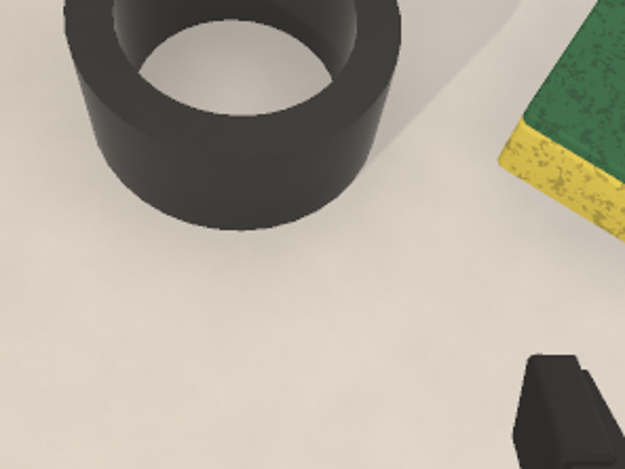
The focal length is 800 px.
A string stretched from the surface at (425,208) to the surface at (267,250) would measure 6 centimetres.
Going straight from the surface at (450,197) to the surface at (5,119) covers 16.1 centimetres.
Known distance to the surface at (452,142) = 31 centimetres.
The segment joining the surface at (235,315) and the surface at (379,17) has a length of 11 centimetres.
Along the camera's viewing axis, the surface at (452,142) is 31 centimetres out.
